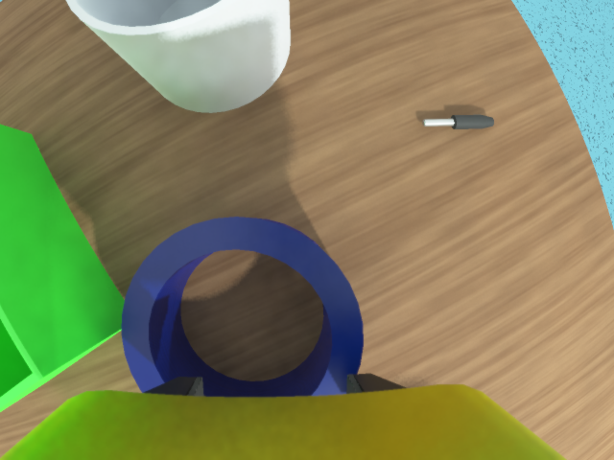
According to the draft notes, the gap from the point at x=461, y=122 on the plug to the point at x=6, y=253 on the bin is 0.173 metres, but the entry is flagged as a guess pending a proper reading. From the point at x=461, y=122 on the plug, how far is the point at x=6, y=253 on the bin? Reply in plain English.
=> Somewhere around 0.224 metres.
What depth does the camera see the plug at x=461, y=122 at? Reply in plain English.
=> I'd estimate 0.189 metres.
